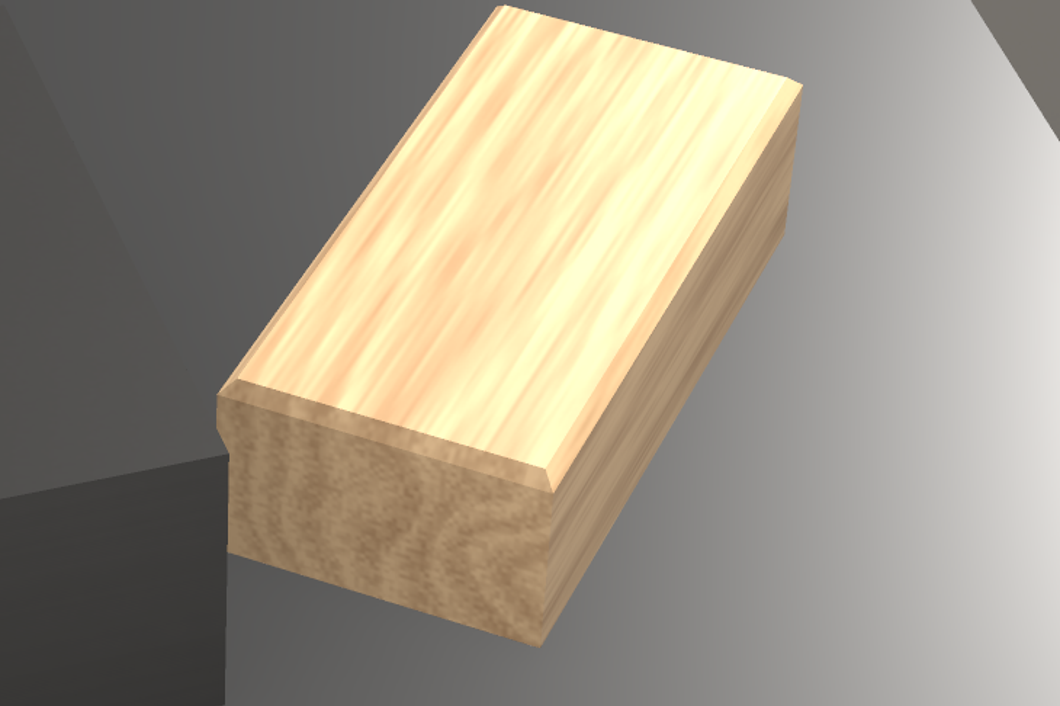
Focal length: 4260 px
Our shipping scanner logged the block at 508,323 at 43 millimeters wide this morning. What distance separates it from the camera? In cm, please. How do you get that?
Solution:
Real size ≈ 4.3 cm (as stated)
Endpoints: (345, 217), (678, 414)
Size in pixels = sqrt((678 - 345)^2 + (414 - 217)^2) = 387 px
Depth = focal length * real size / size in pixels = 4260 * 4.3 / 387 = 47.3 cm
